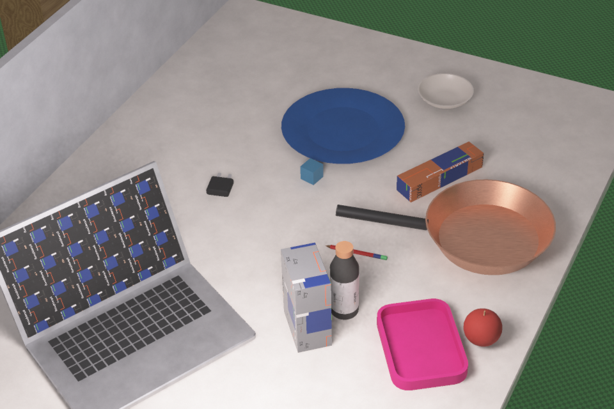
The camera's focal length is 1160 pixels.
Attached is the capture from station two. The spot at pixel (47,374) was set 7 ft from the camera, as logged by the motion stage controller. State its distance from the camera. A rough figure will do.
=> 7 ft.
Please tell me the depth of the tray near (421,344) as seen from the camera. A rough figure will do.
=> Approx. 7 ft.
